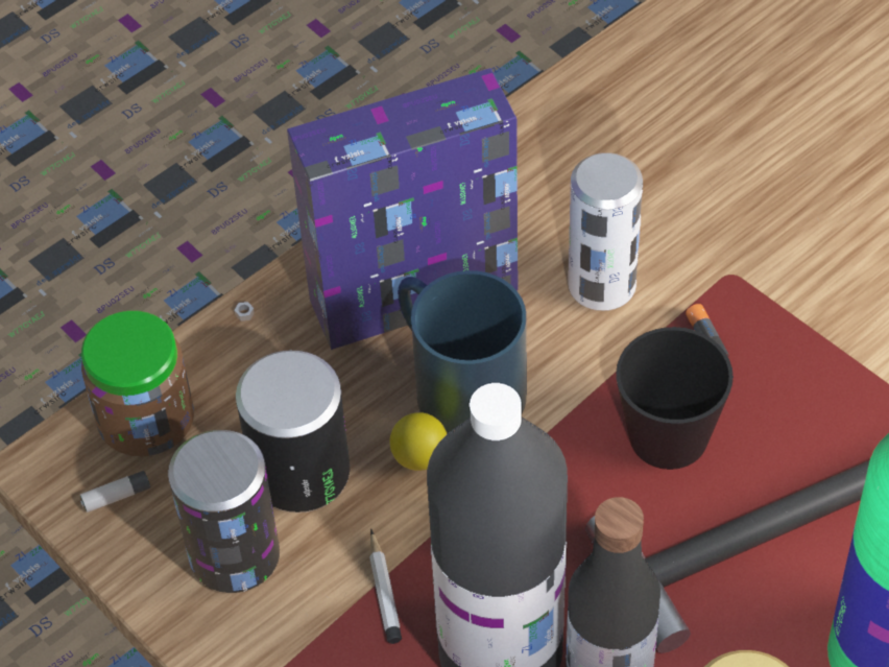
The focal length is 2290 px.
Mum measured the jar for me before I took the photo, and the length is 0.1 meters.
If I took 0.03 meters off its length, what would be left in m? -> That would be 0.07 meters.
